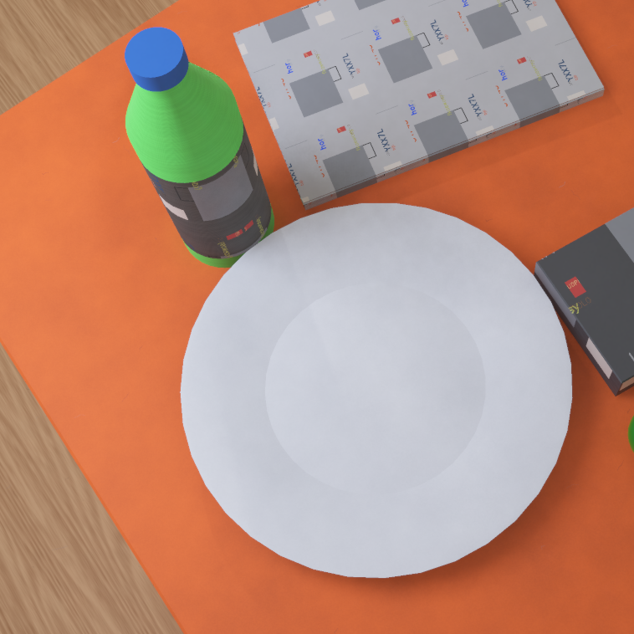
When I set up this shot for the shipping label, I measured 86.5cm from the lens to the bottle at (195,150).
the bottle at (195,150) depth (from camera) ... 86.5cm
